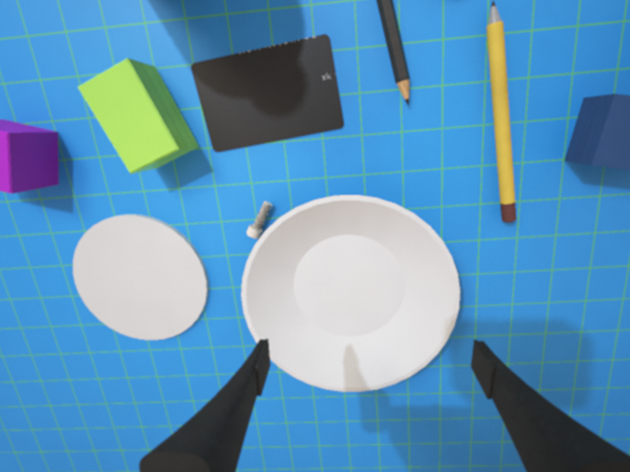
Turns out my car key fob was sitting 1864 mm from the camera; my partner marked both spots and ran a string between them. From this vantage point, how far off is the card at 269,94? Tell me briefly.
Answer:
The camera is 212 mm from the card at 269,94.
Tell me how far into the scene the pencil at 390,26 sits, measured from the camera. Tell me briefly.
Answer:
The depth is 188 mm.
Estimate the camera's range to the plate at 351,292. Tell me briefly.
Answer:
The camera is 244 mm from the plate at 351,292.
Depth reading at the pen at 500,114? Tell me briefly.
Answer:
Close to 196 mm.
